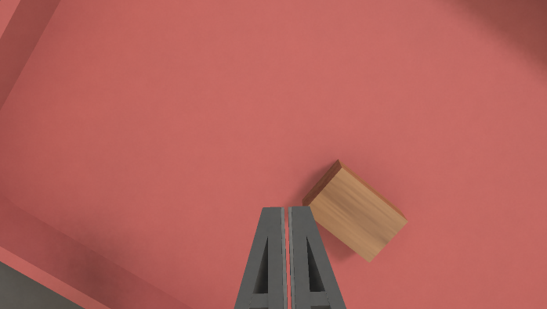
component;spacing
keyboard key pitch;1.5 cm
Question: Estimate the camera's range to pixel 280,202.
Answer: Approximately 20.1 cm.

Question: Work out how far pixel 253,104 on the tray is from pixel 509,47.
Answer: Approximately 9.7 cm.

